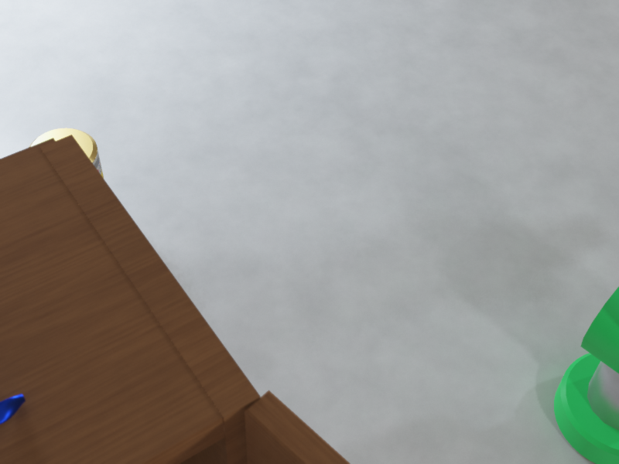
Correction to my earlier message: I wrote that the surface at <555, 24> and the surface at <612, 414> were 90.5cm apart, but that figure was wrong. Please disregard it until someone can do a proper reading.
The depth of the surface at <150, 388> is 37.3cm.
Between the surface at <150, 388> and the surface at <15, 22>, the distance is 100.9cm.
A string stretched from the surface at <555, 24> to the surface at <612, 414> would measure 66.7cm.
